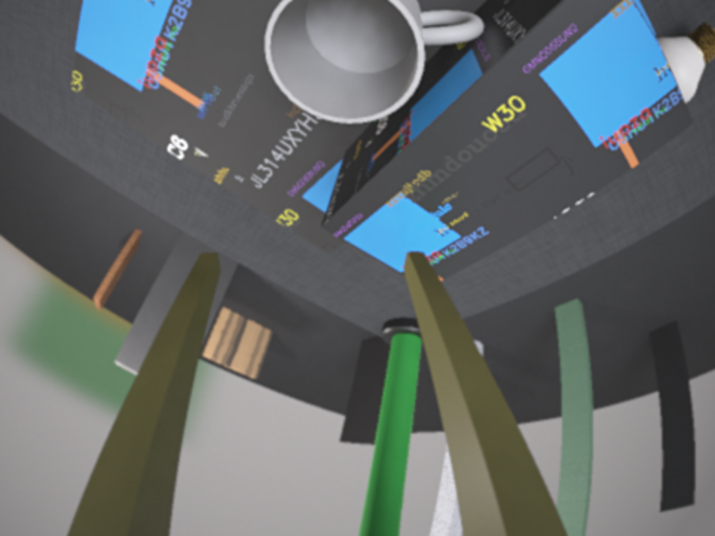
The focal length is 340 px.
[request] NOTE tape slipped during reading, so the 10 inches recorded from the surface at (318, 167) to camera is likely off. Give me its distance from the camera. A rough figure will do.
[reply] about 13 inches
